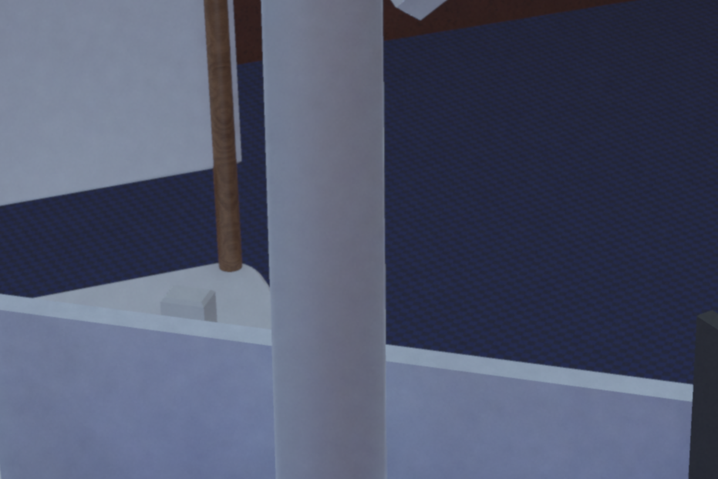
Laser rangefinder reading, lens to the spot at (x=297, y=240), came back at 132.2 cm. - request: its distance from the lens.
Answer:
The camera sees the spot at (x=297, y=240) at a depth of 132.2 cm.
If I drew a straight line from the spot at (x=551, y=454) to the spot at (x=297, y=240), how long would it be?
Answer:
As the crow flies, the spot at (x=551, y=454) to the spot at (x=297, y=240) is 34.4 cm.
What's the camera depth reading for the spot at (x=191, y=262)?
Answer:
The camera sees the spot at (x=191, y=262) at a depth of 403.2 cm.
